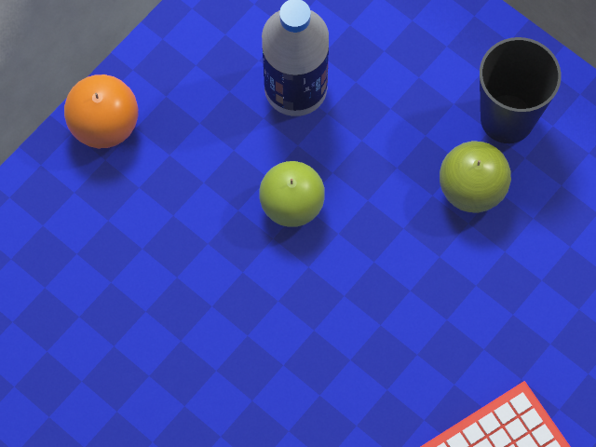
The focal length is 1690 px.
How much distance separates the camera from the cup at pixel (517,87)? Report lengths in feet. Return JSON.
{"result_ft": 5.9}

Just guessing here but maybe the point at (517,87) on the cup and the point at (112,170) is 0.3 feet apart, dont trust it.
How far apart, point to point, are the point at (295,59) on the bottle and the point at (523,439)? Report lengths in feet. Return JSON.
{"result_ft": 1.4}

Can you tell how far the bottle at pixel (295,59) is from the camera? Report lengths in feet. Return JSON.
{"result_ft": 5.5}

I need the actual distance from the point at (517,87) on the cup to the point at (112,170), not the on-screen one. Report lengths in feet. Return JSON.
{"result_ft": 1.4}

